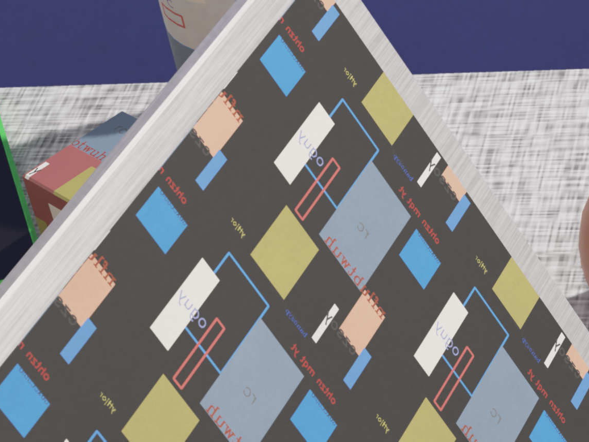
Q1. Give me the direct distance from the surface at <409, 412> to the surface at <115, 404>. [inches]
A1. 3.8

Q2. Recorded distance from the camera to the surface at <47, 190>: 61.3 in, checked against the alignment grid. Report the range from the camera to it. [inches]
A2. 61.3

